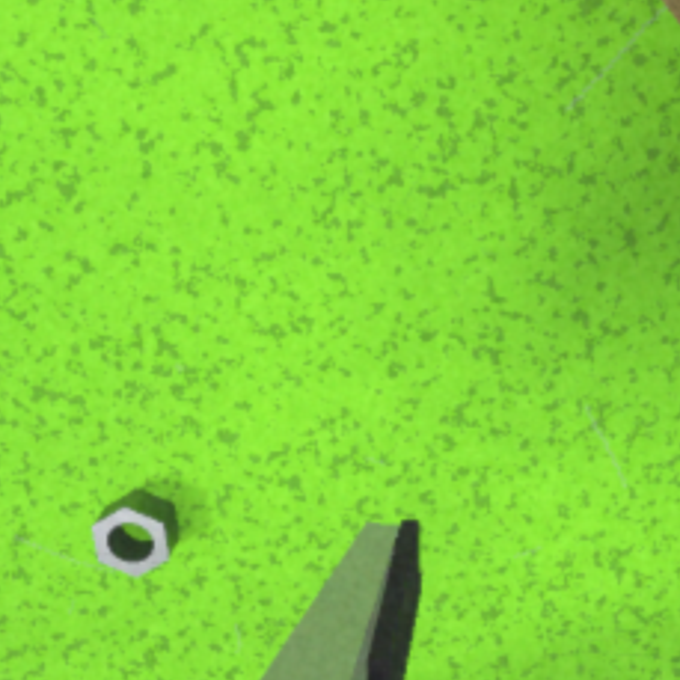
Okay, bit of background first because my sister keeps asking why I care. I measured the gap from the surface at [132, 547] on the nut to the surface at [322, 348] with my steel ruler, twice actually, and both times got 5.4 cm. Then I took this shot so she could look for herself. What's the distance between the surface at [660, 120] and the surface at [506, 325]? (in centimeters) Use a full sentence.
The direct distance between the surface at [660, 120] and the surface at [506, 325] works out to 4.5 cm.
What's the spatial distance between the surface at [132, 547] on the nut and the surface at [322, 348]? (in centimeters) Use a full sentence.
Taking depth into account, the surface at [132, 547] on the nut and the surface at [322, 348] are 5.4 cm apart.
